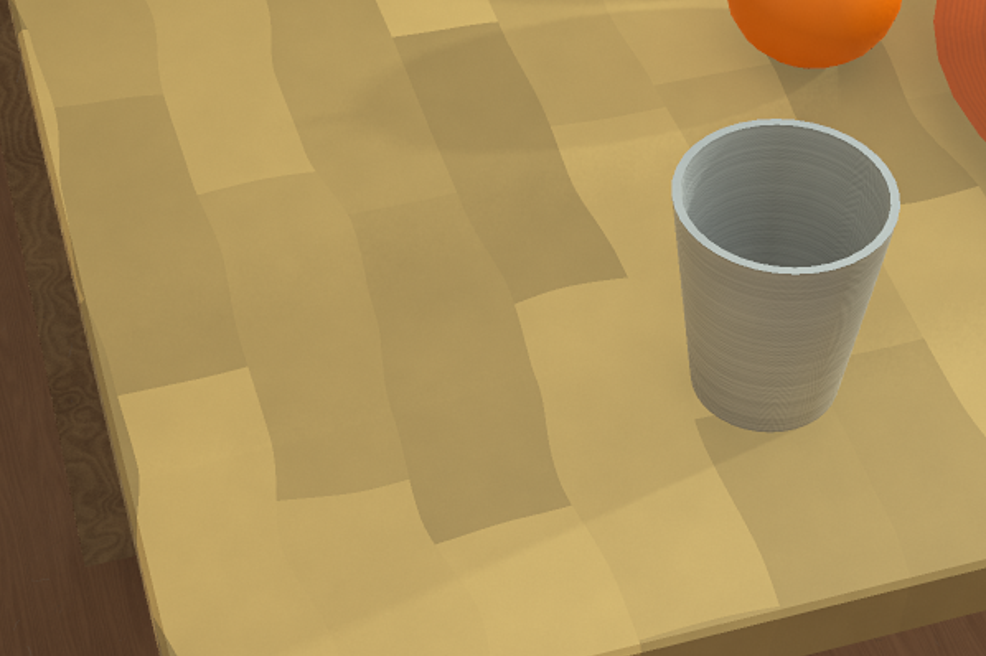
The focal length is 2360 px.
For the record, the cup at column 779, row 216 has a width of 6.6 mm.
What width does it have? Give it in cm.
Roughly 6.6 cm. The 6.6 mm figure must have the wrong number or unit.
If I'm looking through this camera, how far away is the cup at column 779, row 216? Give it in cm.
About 81.2 cm.
